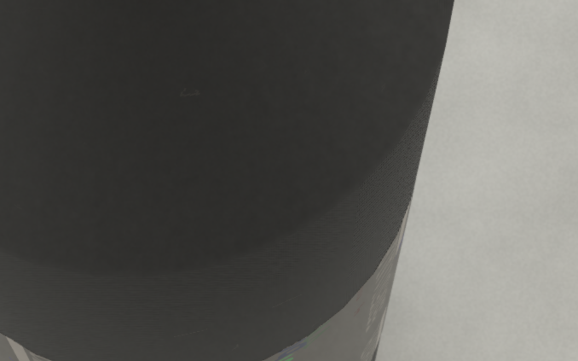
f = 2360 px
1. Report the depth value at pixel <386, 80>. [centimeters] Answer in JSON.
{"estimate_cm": 30.7}
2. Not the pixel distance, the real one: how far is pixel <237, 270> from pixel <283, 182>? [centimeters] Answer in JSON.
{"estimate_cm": 1.9}
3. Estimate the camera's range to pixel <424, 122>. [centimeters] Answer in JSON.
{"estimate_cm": 33.8}
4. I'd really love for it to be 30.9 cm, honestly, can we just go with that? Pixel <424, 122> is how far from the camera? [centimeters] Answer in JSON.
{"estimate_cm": 33.8}
